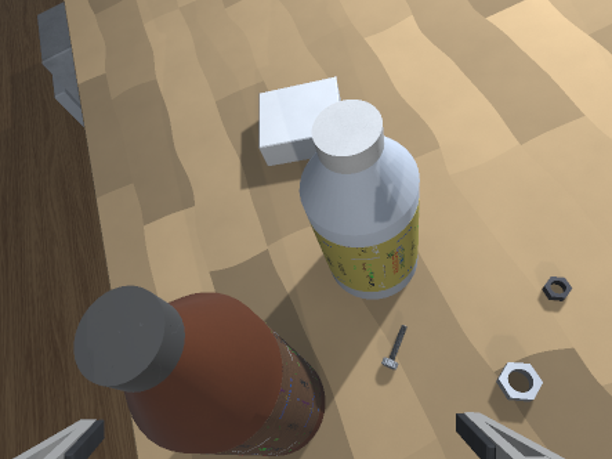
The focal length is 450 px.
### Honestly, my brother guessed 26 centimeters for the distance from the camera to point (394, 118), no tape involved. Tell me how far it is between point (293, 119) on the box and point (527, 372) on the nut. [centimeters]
23.4

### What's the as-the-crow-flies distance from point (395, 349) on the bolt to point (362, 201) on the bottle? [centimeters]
11.5

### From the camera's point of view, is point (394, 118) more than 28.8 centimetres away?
yes

